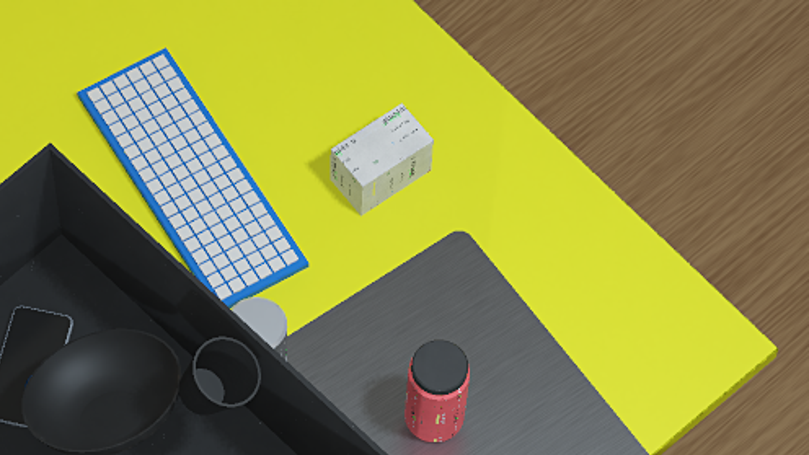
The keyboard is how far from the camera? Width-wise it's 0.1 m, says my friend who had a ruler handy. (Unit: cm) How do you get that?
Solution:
Physical span = 10.0 cm (given)
Edge pixels: (150, 207), (234, 152)
Span in pixels = sqrt((234 - 150)**2 + (207 - 152)**2) = 100 px
Focal length ~ 3090 px
Depth = focal length * physical span / span in pixels = 3090 * 10.0 / 100 = 309.0 cm
